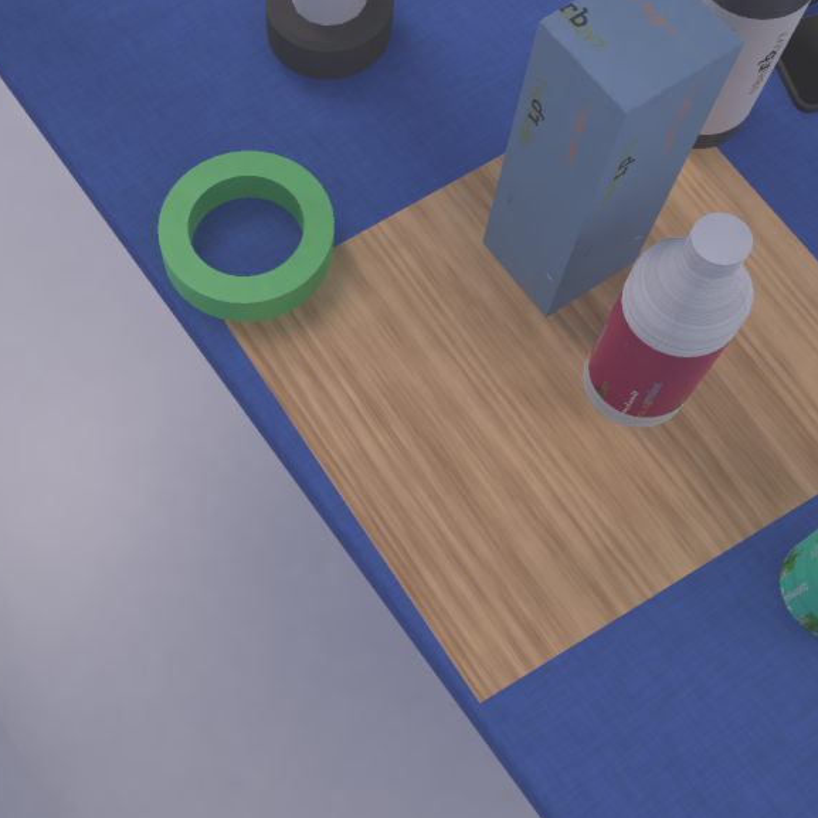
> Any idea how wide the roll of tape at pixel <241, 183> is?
11.2 centimetres or so.
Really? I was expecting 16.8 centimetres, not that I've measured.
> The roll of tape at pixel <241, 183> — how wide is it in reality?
11.2 centimetres, roughly.
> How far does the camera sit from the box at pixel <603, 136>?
Somewhere near 56.7 centimetres.
